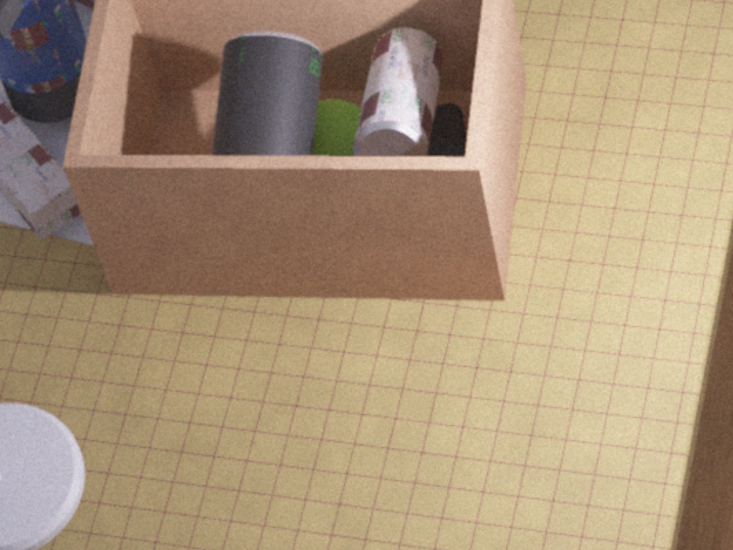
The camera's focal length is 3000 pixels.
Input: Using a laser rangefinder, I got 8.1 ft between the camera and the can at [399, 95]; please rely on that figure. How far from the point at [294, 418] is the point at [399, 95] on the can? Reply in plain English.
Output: Straight line: 0.9 ft.
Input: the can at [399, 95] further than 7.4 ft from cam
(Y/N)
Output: Y.
